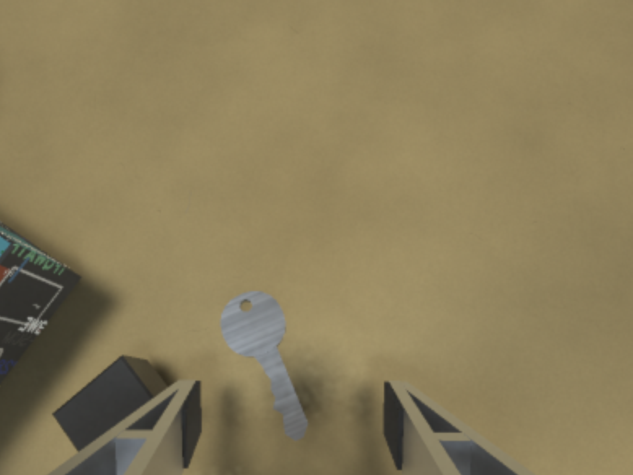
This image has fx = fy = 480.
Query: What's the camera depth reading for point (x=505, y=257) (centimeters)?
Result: about 16.2 cm
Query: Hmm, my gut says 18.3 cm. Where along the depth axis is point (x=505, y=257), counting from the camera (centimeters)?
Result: about 16.2 cm
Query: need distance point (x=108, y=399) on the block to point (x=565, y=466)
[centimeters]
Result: about 13.1 cm
